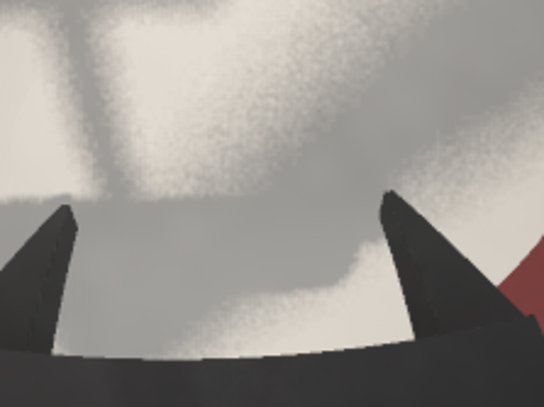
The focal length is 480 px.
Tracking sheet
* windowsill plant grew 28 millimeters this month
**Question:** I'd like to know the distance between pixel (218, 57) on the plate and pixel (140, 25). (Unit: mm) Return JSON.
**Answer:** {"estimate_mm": 22}

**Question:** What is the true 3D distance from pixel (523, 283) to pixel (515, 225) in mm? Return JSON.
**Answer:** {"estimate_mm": 91}

